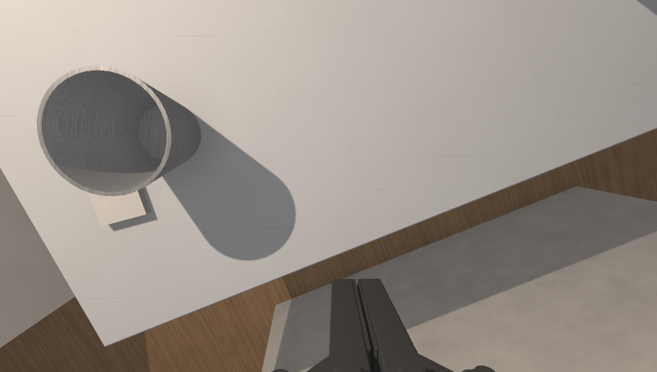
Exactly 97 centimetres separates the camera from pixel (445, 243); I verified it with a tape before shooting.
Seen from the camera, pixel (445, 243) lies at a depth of 97 centimetres.
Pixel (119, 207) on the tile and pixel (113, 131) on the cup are 8 centimetres apart.
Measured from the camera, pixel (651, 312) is 50.2 centimetres away.
